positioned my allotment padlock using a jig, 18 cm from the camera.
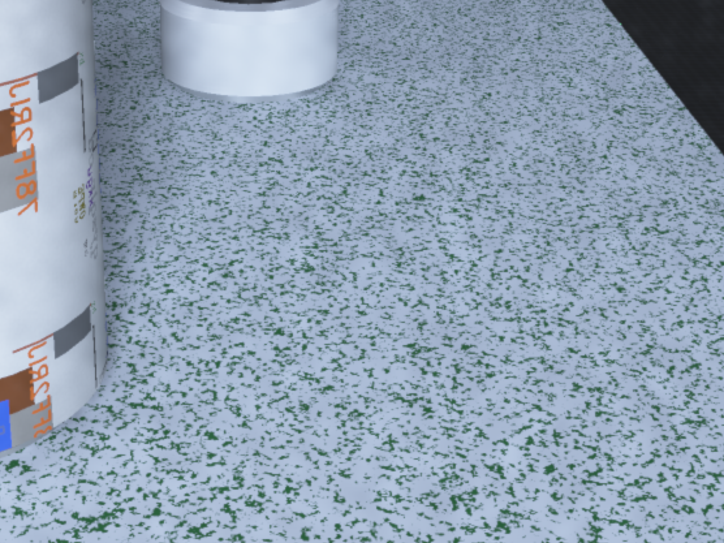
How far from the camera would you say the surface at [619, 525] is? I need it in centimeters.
28.9 cm.
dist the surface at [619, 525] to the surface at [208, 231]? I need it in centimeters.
16.7 cm.
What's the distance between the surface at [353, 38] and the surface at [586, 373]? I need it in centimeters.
28.1 cm.
